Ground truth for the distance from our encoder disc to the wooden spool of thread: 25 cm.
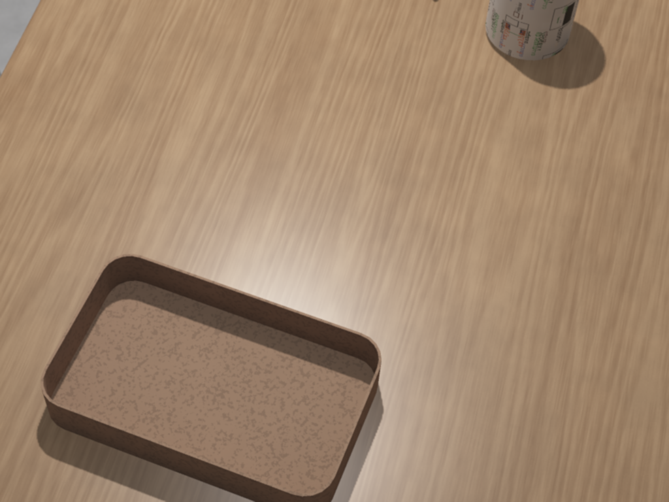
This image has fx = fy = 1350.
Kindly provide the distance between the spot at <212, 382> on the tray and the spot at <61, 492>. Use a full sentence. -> From the spot at <212, 382> on the tray to the spot at <61, 492> it is 14.4 cm.
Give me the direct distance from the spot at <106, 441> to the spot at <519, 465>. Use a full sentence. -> From the spot at <106, 441> to the spot at <519, 465> it is 31.7 cm.
